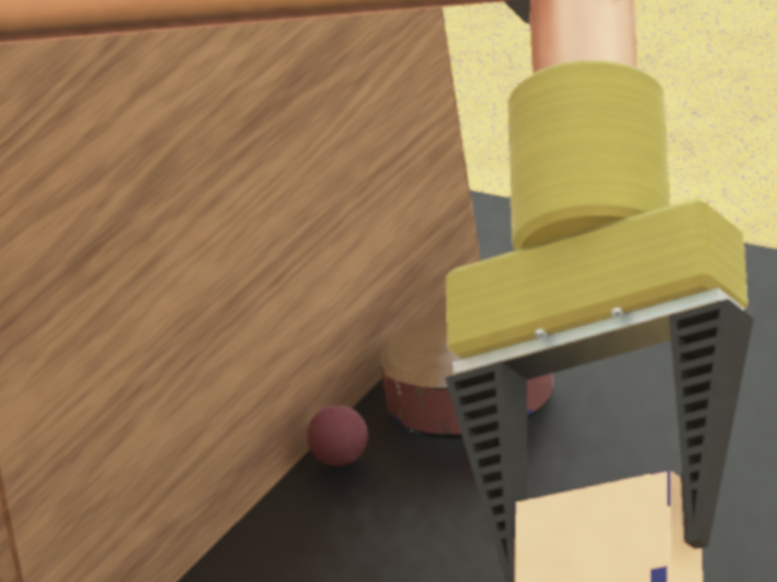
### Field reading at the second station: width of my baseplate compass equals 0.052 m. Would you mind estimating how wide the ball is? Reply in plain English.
Looks like 0.03 m.

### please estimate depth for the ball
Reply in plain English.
The depth is 2.3 m.

